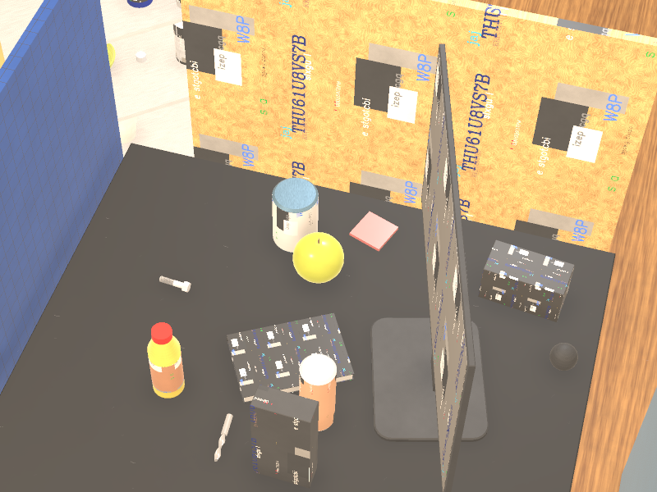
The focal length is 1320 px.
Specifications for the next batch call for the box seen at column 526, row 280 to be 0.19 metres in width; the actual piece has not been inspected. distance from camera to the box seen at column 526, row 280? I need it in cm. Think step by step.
Actual span: about 13.1 cm
Edge pixels: (484, 267), (566, 293)
Apparent span = sqrt((566 - 484)^2 + (293 - 267)^2) = 86 px
Depth = focal length * actual span / apparent span = 1320 * 13.1 / 86 = 201.1 cm
